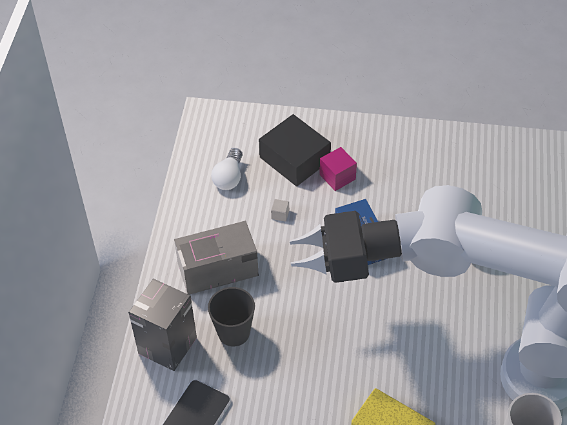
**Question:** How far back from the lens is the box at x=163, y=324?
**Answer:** 1.66 m

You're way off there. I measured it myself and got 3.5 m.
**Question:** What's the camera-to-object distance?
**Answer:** 3.5 m

